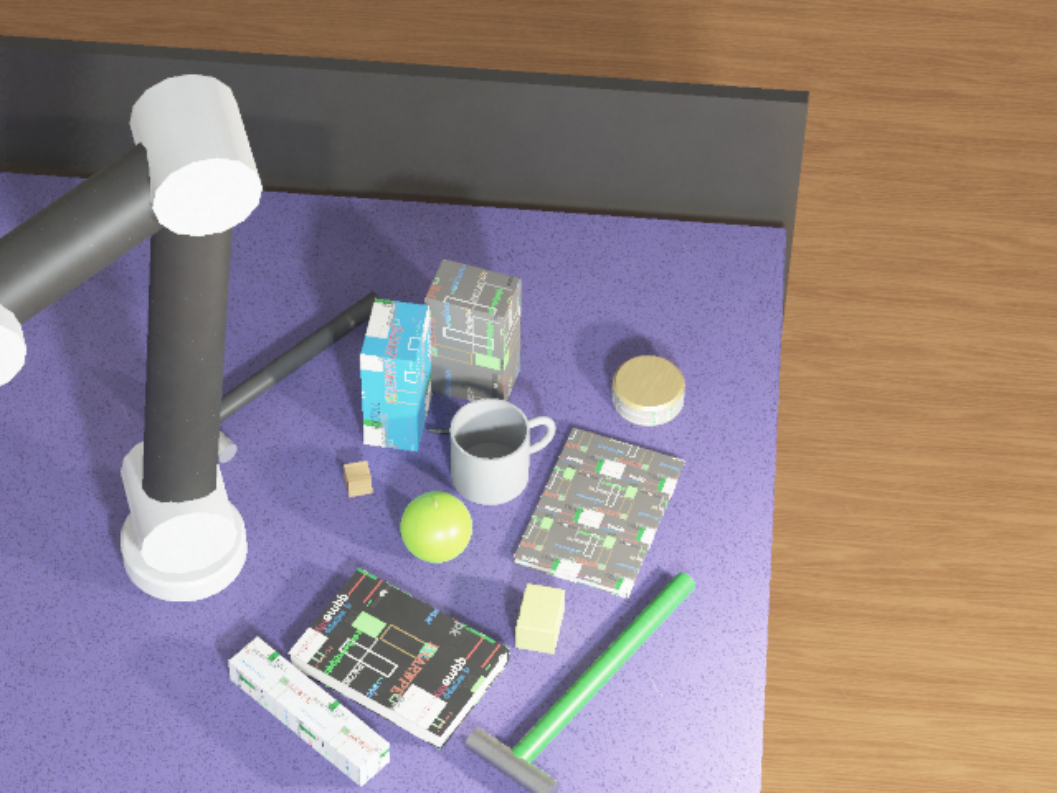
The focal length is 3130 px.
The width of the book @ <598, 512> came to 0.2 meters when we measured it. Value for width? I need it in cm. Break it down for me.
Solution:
Actual size = 20.0 cm (from the question)
There's nothing to calculate: the width is 20.0 cm.
